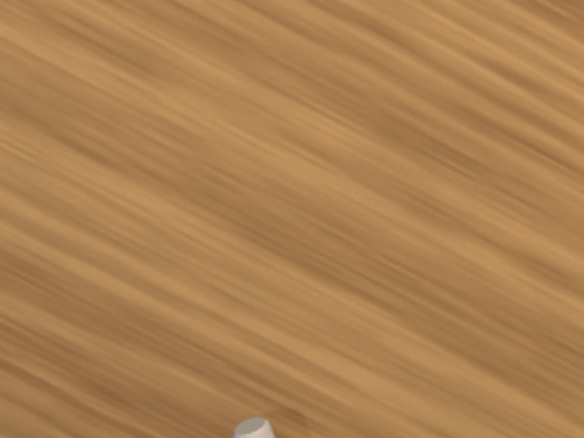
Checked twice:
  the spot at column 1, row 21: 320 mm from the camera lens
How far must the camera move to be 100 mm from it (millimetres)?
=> 220 mm
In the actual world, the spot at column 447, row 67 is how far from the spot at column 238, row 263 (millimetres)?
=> around 95 mm
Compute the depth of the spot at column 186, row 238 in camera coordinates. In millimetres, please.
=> around 343 mm
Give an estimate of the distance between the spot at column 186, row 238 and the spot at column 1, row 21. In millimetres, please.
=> around 96 mm
